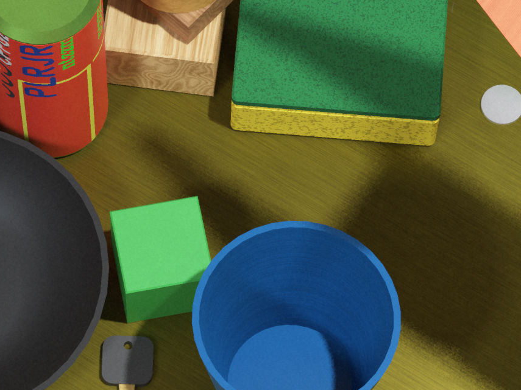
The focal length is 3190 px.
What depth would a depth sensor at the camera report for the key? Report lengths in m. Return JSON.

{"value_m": 1.43}

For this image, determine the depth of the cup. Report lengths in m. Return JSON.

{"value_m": 1.44}

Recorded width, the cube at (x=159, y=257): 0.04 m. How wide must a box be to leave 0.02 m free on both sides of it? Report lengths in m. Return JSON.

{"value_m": 0.08}

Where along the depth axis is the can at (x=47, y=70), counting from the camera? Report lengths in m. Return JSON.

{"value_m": 1.32}

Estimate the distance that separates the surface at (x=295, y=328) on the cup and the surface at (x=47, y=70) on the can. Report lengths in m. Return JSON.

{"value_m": 0.16}

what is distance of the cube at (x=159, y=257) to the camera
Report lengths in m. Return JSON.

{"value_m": 1.36}

